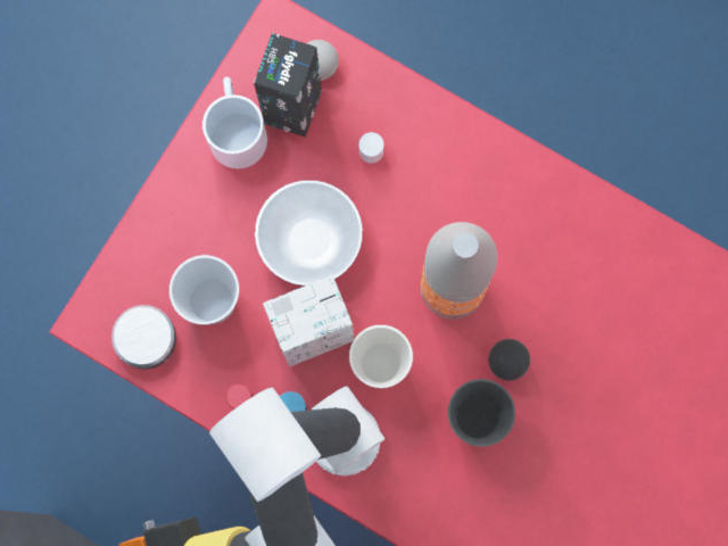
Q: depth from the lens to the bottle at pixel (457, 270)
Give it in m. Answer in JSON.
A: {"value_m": 1.88}
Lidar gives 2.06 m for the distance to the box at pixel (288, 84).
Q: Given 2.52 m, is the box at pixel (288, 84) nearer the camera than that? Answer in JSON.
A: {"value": true}
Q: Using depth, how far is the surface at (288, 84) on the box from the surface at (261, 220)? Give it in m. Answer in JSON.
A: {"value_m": 0.22}
